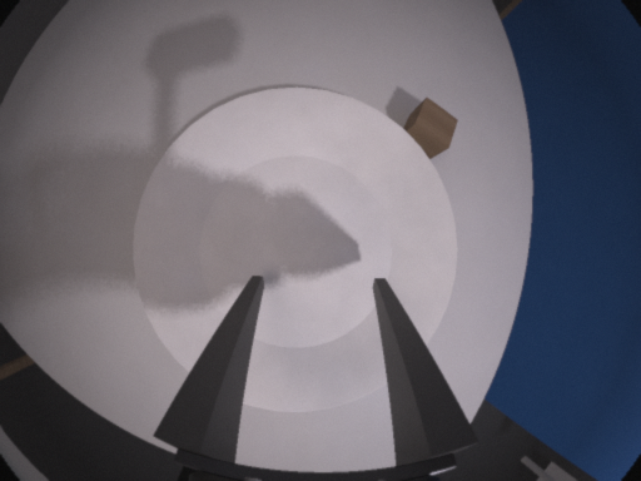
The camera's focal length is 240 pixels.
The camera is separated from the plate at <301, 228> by 16.2 cm.
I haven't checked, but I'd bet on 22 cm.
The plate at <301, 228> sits 16.2 cm from the camera.
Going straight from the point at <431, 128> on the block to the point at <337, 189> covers 8.3 cm.
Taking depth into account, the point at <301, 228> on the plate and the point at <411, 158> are 9.6 cm apart.
